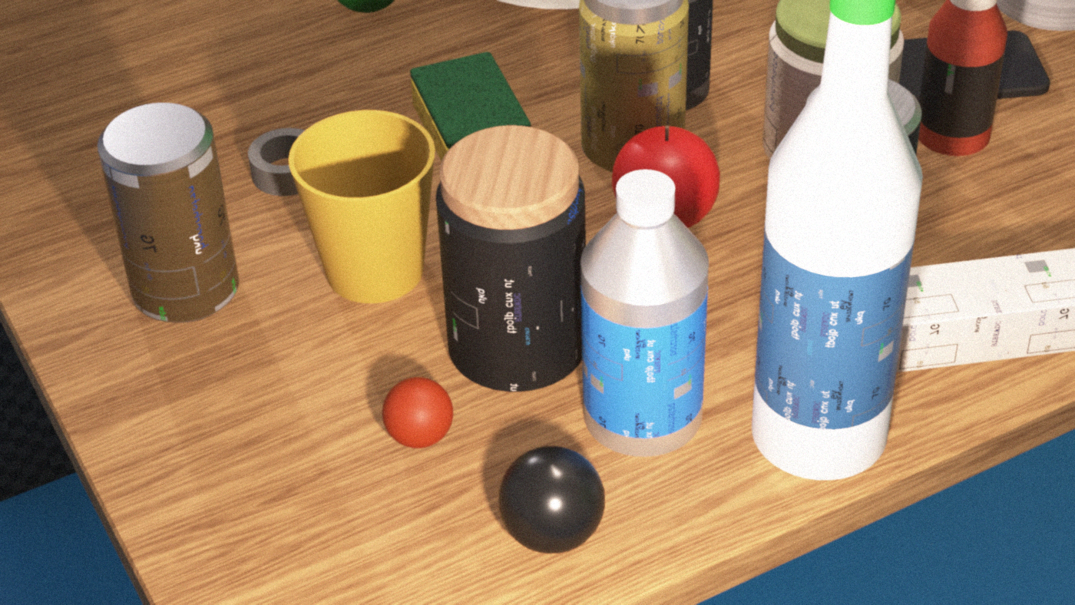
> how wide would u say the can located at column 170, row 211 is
6.5 centimetres
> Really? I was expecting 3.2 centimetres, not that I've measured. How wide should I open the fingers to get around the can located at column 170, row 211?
6.5 centimetres
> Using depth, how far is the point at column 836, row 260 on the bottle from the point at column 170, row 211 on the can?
39 centimetres
